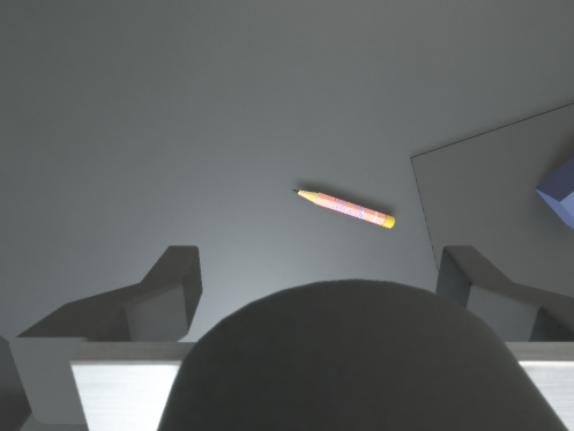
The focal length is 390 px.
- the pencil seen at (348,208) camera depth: 31 cm.
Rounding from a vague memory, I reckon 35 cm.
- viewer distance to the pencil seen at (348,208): 31 cm.
